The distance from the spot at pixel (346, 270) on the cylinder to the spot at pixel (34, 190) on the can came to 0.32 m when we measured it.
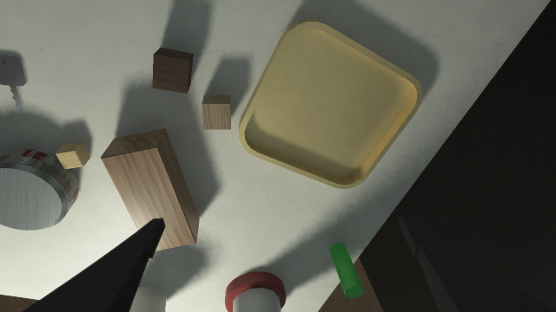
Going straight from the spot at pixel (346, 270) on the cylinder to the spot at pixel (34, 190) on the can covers 0.32 m.
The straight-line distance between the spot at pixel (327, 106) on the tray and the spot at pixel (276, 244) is 0.19 m.
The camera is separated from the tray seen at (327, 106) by 0.3 m.
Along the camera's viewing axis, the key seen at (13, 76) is 0.25 m out.
